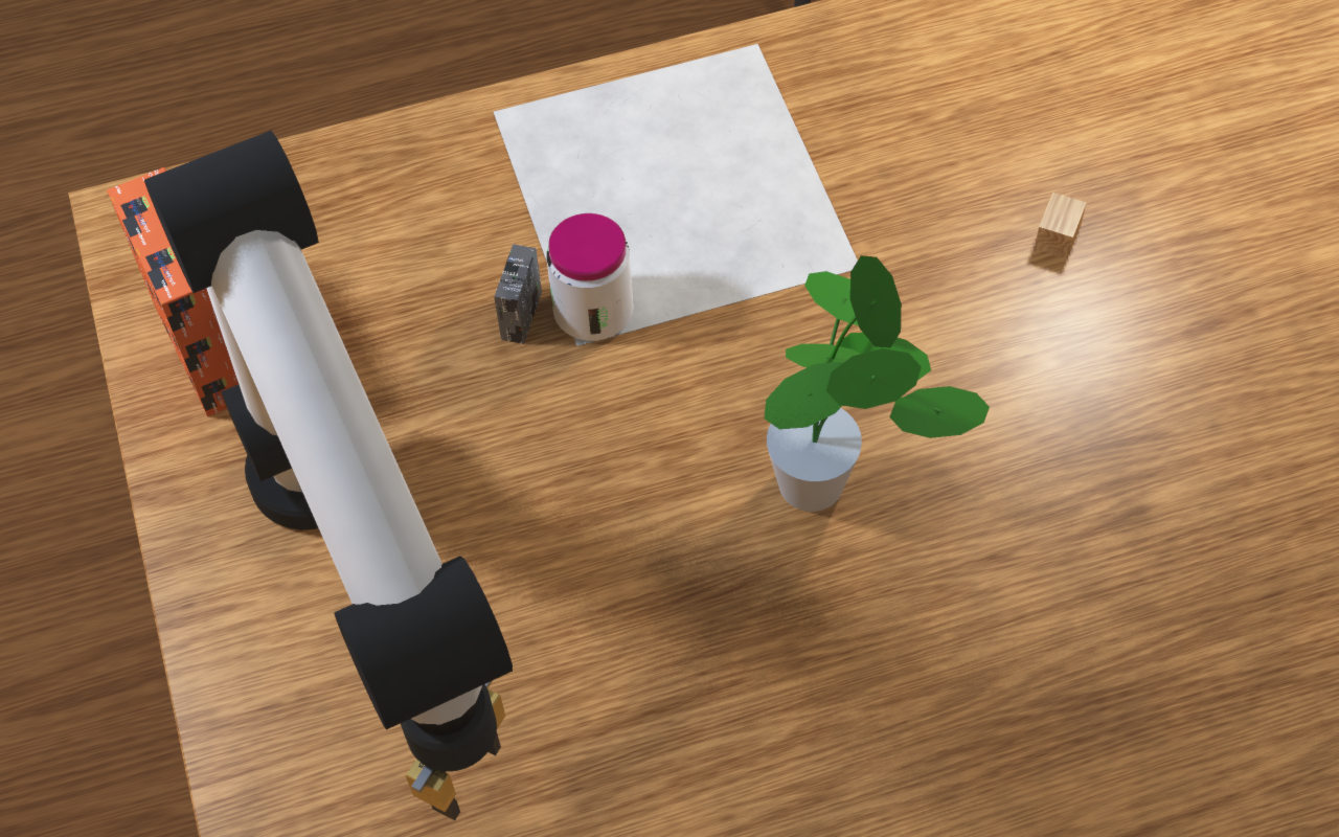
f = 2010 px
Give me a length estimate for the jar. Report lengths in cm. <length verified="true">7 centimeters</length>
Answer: 7 centimeters
